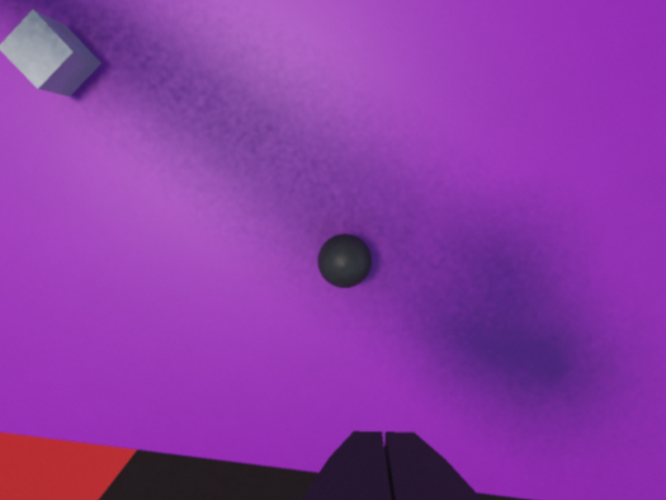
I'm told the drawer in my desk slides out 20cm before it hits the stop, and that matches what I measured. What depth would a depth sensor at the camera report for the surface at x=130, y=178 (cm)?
36cm
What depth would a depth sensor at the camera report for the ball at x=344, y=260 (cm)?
32cm
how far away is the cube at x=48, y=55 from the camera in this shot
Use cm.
32cm
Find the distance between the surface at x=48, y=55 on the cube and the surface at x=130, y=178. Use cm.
9cm
